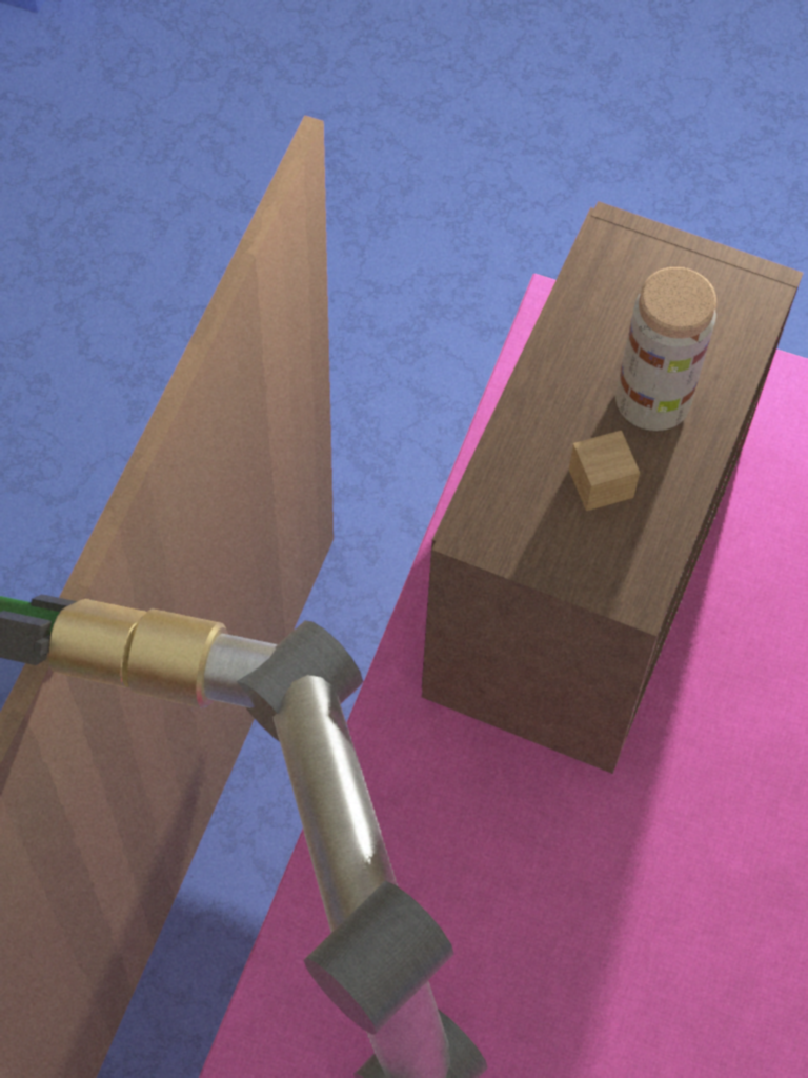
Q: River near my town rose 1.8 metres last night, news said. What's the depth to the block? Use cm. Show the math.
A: Actual size: about 5.0 cm
Edges: (574, 478), (634, 461)
Size in pixels = sqrt((634 - 574)^2 + (478 - 461)^2) = 62 px
Focal length: about 1930 px
Distance = focal length * actual size / size in pixels = 1930 * 5.0 / 62 = 155.6 cm
